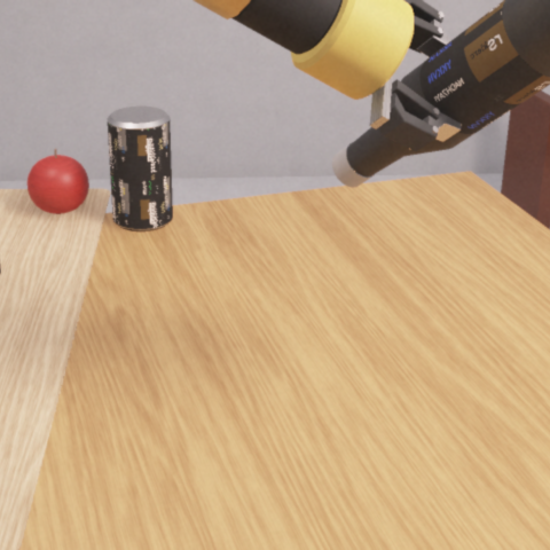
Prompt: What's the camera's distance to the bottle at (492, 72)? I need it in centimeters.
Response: 67.4 centimeters

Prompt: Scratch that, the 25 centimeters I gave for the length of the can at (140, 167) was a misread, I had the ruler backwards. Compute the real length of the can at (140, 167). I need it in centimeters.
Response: 13.1 centimeters

